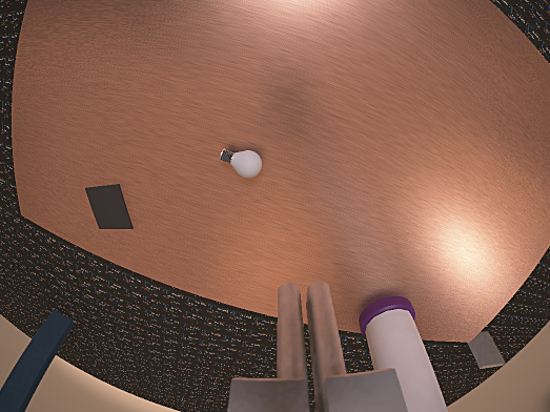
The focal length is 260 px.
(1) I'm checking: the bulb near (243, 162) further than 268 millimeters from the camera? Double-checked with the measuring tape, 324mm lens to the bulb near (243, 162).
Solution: Yes
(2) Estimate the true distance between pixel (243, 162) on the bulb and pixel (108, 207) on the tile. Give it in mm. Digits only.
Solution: 277
